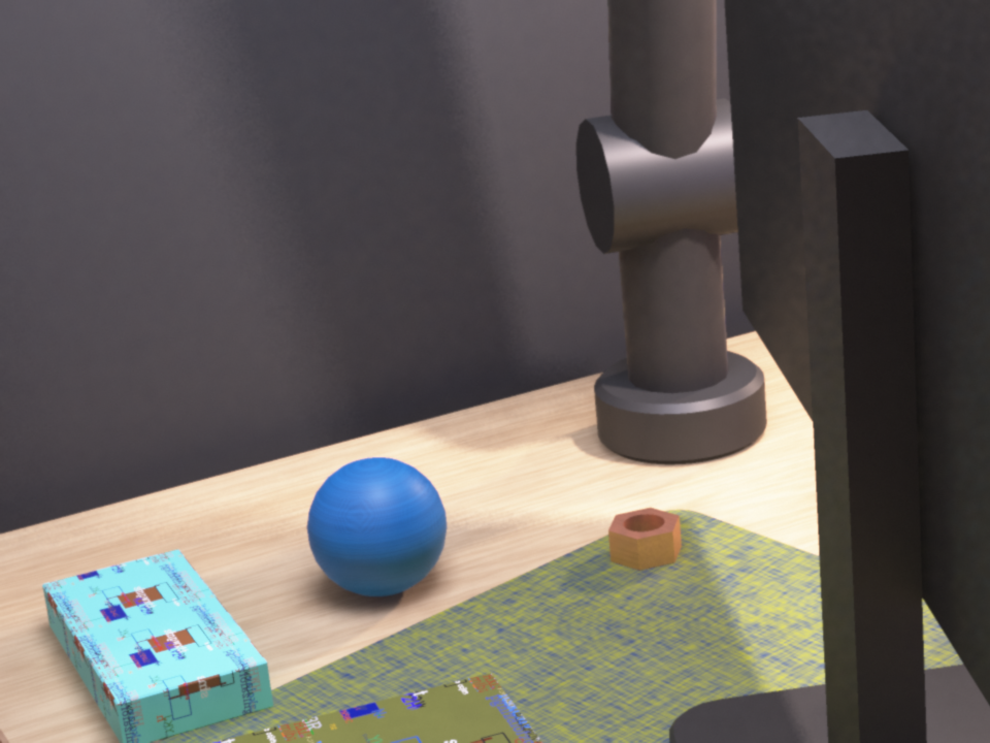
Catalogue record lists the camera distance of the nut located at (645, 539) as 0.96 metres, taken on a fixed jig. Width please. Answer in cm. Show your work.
Distance from the camera = 96.0 cm (your figure)
Endpoints: (610, 541), (680, 536)
Size in the image = √((680 - 610)² + (541 - 536)²) = 70 px
Focal length ≈ 2320 px
Physical size = distance from the camera · size in the image / focal length = 96.0 · 70 / 2320 = 2.9 cm
